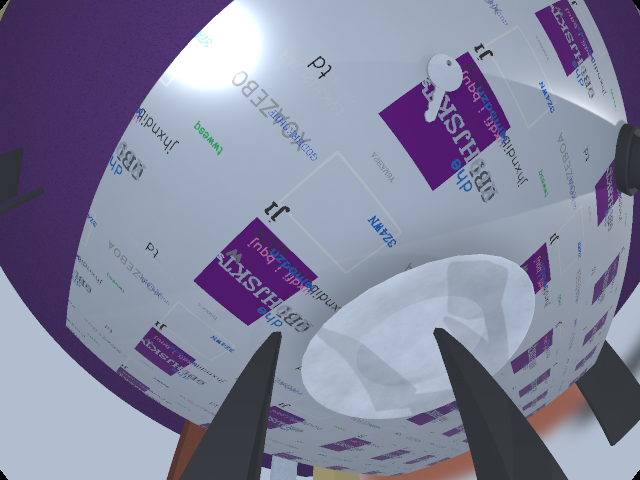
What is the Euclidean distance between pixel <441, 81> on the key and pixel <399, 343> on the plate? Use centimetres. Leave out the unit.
21.2
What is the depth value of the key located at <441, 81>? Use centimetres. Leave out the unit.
11.5
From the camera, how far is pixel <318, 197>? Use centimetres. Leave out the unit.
15.1
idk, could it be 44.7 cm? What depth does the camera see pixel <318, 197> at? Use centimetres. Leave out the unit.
15.1
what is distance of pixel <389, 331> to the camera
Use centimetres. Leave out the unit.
19.7
